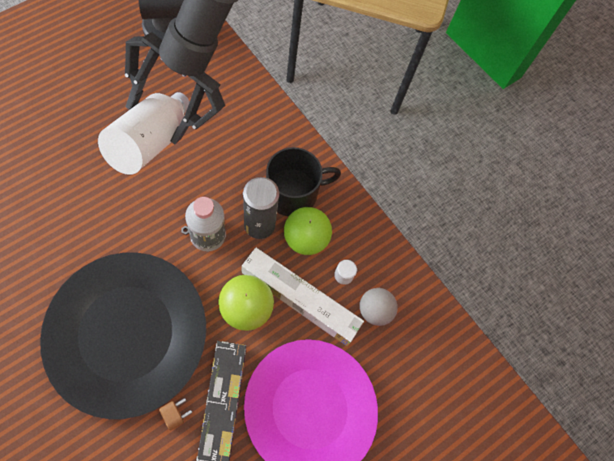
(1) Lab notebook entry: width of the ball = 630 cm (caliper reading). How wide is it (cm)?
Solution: I think there's been a mix-up: it looks like 5.5 cm, not 630 cm.
